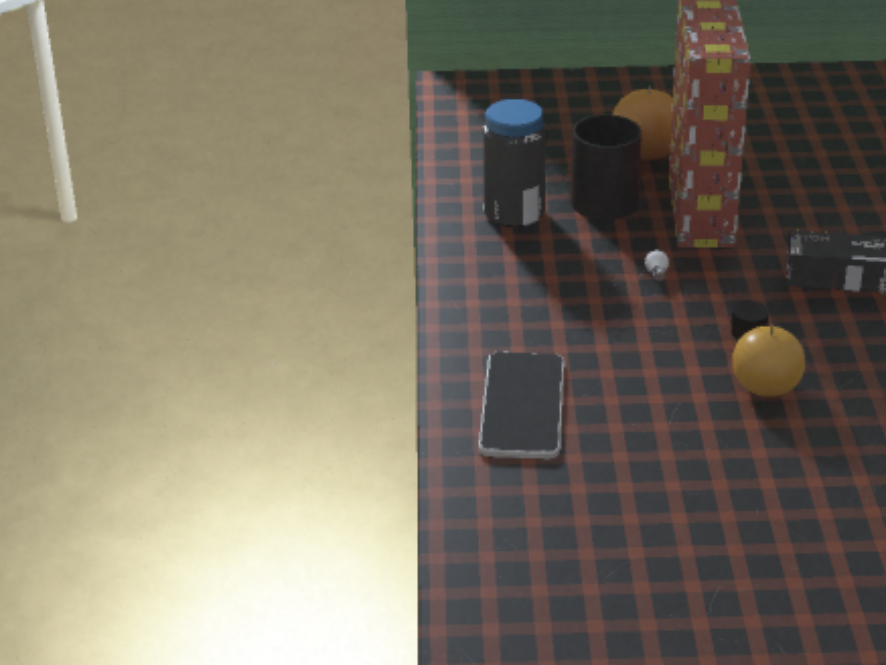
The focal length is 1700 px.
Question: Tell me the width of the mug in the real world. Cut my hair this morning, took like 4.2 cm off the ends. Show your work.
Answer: Distance from the camera ≈ 179.6 cm
Edges: (572, 167), (639, 167)
Apparent size = 639 - 572 = 67 px
True size = distance from the camera · apparent size / focal length = 179.6 · 67 / 1700 = 7.1 cm
